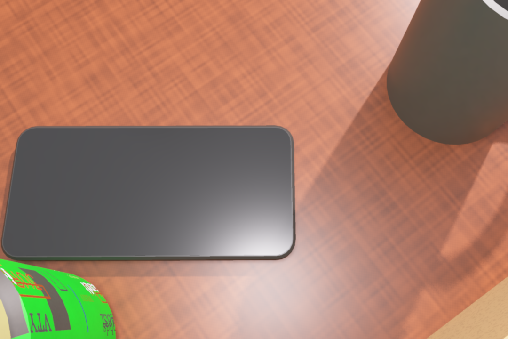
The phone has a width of 7.4 cm.
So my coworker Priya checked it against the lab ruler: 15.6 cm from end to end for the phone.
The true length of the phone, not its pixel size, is 15.6 cm.
